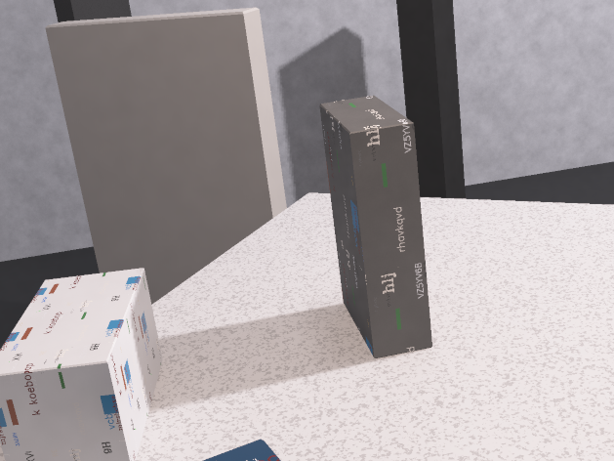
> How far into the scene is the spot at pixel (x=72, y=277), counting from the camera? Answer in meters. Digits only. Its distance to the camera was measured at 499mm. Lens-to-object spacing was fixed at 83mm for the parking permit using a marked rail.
0.499
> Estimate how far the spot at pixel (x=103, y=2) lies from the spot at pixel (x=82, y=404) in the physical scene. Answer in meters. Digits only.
1.403
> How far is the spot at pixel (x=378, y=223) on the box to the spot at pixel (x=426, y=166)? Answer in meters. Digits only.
1.777
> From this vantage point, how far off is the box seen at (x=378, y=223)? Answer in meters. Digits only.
0.465
